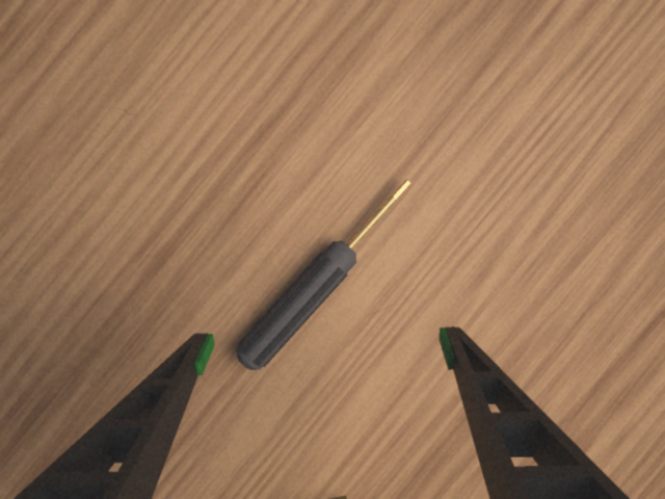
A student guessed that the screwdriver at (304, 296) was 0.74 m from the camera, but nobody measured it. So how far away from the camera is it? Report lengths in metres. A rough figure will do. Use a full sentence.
The z-distance from the camera to the screwdriver at (304, 296) is 0.22 m.
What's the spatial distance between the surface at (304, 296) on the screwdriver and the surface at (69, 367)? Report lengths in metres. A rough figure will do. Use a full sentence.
The segment joining the surface at (304, 296) on the screwdriver and the surface at (69, 367) has a length of 0.11 m.
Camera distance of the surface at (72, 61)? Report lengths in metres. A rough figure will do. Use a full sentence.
Measured from the camera, the surface at (72, 61) is 0.21 m away.
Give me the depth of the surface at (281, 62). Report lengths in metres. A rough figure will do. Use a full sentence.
The depth of the surface at (281, 62) is 0.22 m.
